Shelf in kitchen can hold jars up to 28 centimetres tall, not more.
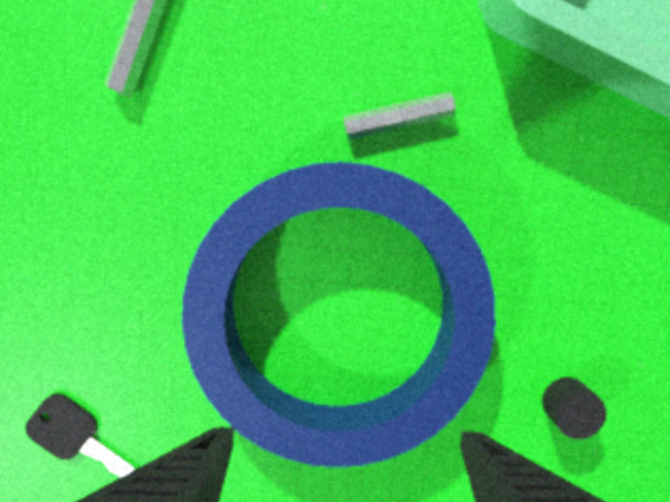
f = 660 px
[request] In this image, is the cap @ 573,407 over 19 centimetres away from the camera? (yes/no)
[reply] yes
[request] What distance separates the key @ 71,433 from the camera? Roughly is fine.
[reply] 24 centimetres
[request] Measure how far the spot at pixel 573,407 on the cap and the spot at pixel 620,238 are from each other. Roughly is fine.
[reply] 6 centimetres
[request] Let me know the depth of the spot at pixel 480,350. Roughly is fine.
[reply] 22 centimetres
